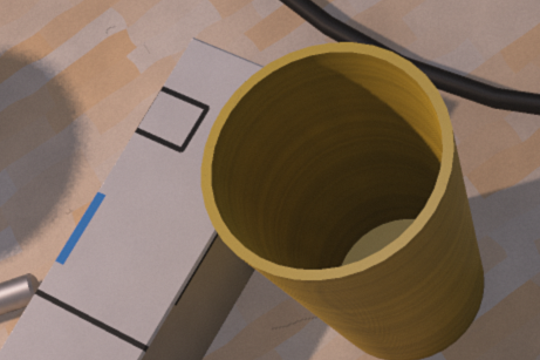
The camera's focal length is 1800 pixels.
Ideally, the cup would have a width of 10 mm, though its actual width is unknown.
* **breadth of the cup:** 68 mm
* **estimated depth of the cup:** 559 mm
